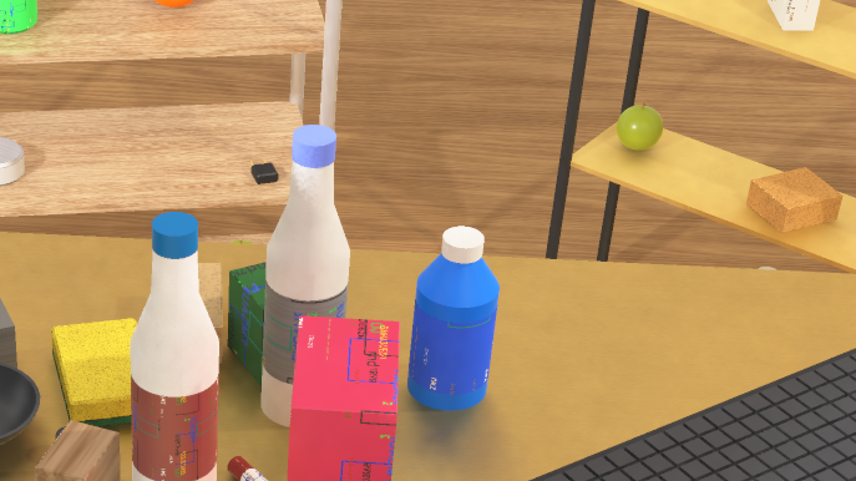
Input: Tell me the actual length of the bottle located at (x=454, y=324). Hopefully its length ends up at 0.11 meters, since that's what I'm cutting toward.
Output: About 0.14 meters
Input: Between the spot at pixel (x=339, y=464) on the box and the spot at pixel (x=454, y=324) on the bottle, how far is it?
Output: About 0.26 meters
